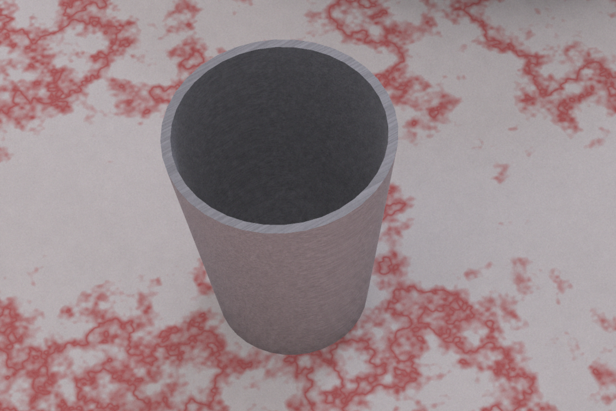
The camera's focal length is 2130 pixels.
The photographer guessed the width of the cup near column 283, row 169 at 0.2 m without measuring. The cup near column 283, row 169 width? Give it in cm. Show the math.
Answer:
Distance from the camera ≈ 64.5 cm
Opposite edges: (191, 232), (395, 152)
Size in pixels = √((395 - 191)² + (232 - 152)²) = 219 px
True size = distance from the camera · size in pixels / focal length = 64.5 · 219 / 2130 = 6.6 cm
